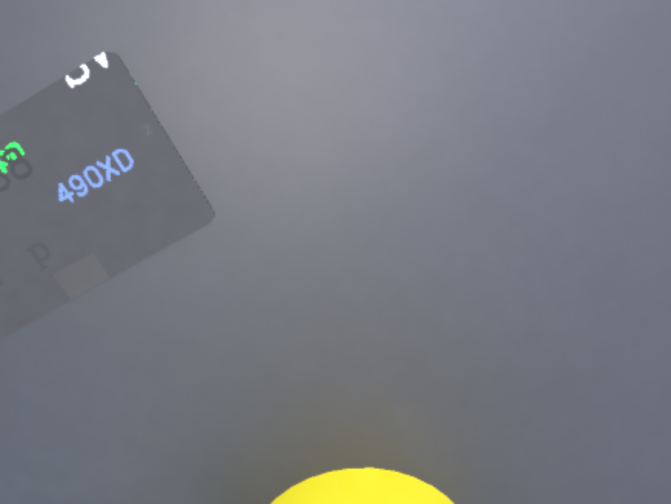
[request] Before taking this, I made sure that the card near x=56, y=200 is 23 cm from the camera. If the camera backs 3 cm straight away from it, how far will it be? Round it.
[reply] 26 cm
